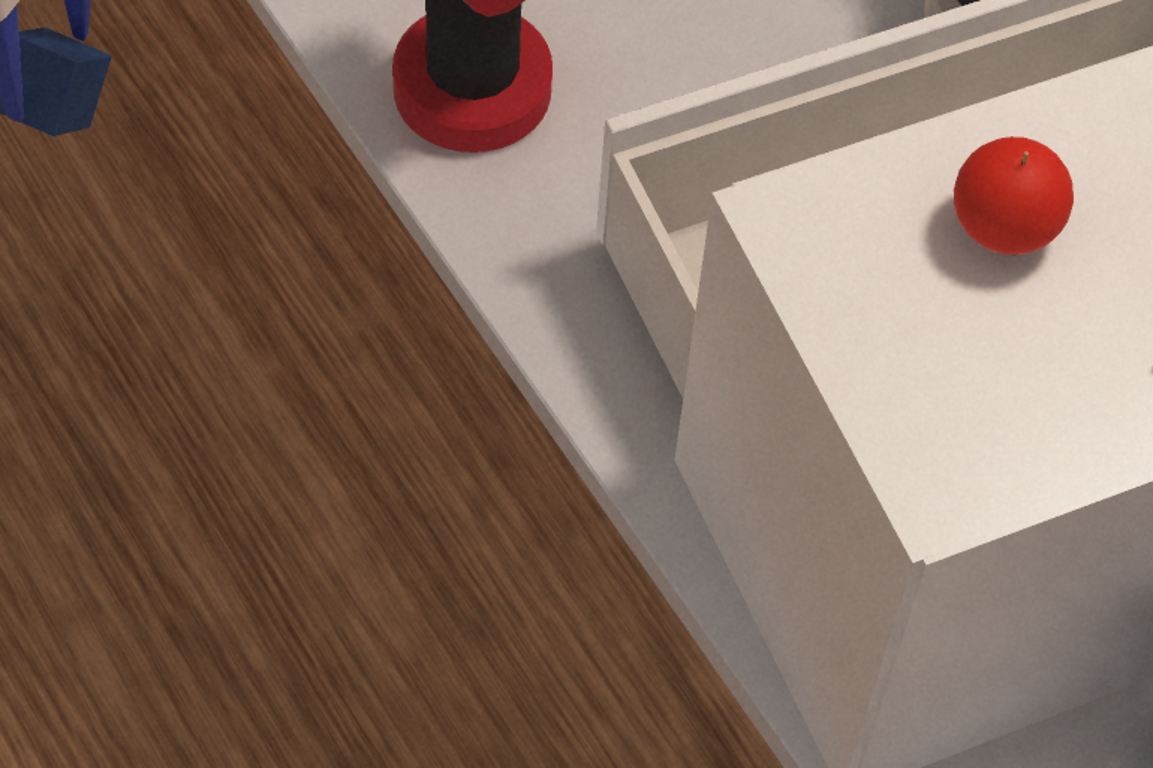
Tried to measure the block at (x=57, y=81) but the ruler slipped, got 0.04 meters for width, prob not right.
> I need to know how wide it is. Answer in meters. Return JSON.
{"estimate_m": 0.05}
